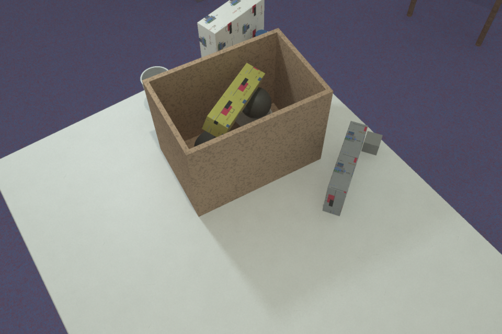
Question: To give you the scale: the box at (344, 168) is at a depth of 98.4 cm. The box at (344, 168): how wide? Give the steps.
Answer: Depth = 98.4 cm, as given
Opposite edges: (335, 165), (354, 171)
Span in pixels = √((354 − 335)² + (171 − 165)²) = 20 px
Focal length ≈ 500 px
Physical span = depth × span in pixels ÷ focal length = 98.4 × 20 ÷ 500 = 3.9 cm
